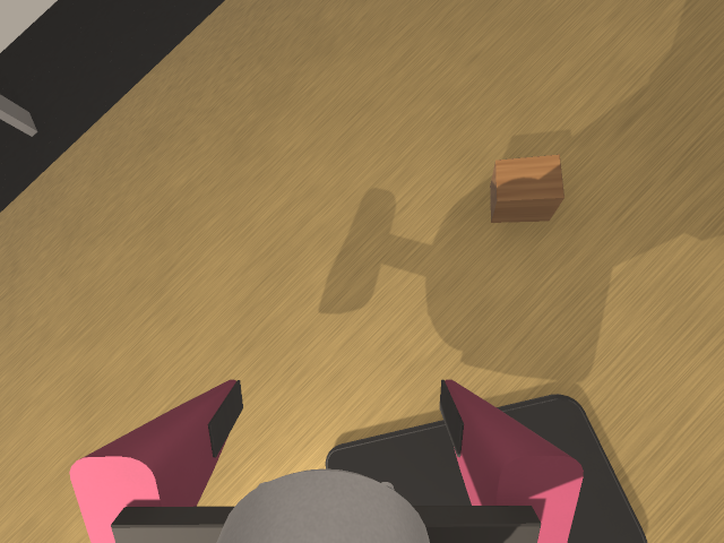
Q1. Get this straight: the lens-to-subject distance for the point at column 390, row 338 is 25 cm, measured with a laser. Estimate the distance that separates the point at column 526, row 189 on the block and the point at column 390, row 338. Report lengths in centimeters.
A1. 15.9 cm

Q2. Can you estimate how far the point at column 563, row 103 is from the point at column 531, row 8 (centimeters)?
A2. 14.1 cm

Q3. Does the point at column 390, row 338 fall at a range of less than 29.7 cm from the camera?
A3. Yes

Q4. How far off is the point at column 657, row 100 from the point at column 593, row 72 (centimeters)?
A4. 6 cm

